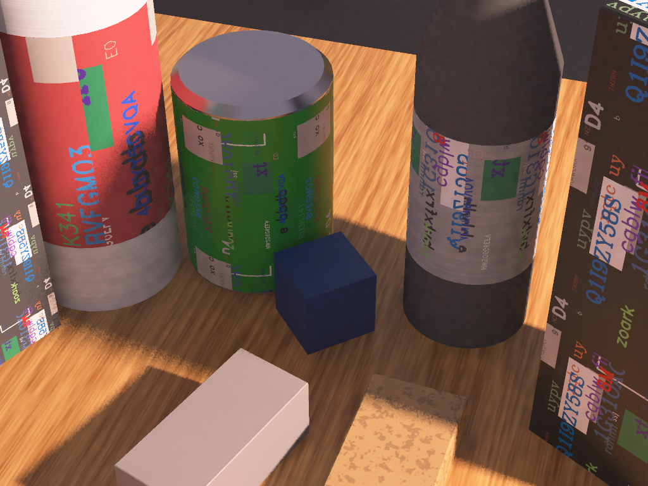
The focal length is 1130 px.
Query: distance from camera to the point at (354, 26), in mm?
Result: The camera is 2058 millimeters from the point at (354, 26).
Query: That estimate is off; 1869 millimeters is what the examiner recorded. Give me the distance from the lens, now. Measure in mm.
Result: It's 1869 millimeters.
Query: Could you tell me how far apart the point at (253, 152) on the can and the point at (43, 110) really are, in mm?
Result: 83 millimeters
